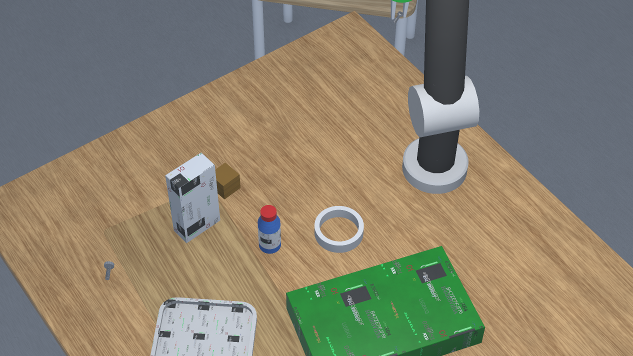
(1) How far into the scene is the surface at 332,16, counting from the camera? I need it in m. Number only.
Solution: 3.51
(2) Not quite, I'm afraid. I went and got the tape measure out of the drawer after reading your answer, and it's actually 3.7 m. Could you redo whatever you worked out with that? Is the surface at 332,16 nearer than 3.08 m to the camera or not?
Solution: nope
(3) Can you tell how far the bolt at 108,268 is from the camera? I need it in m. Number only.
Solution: 2.24
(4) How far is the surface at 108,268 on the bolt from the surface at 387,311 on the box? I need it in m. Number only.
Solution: 0.56
